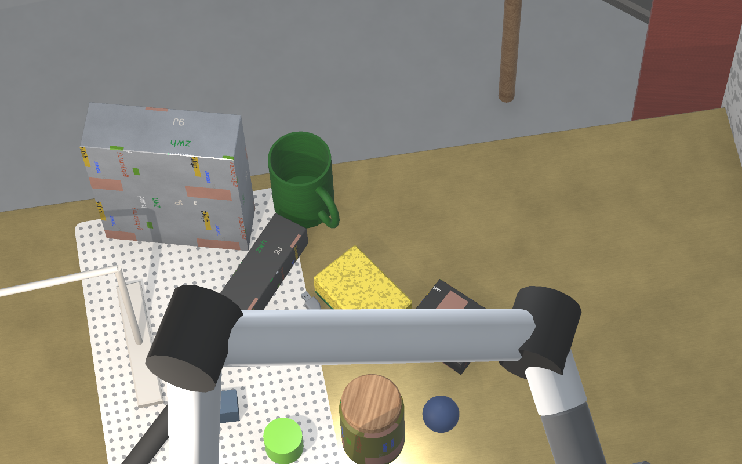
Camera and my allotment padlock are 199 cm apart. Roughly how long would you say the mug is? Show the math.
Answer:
Depth ≈ 238.1 cm
Edges: (295, 131), (308, 227)
Apparent size = √((308 - 295)² + (227 - 131)²) = 97 px
Focal length ≈ 1970 px
True size = depth × apparent size / focal length = 238.1 × 97 / 1970 = 11.7 cm
